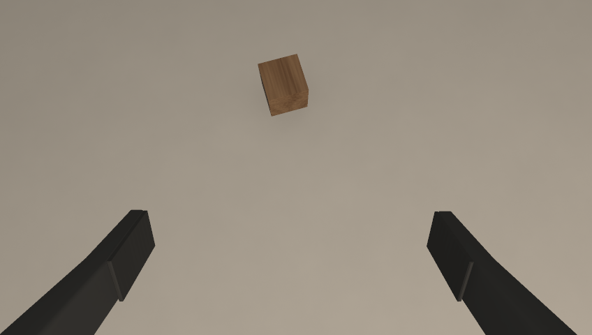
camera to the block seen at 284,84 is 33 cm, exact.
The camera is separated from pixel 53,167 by 35.5 cm.
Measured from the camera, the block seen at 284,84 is 33 cm away.
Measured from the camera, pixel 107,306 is 10.8 cm away.
